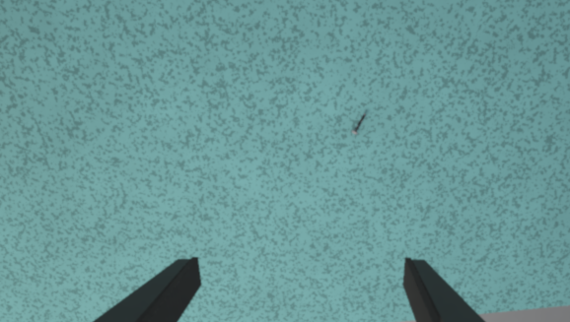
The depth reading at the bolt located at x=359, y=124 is 10.9 inches.
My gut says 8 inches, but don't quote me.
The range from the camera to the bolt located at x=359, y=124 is 10.9 inches.
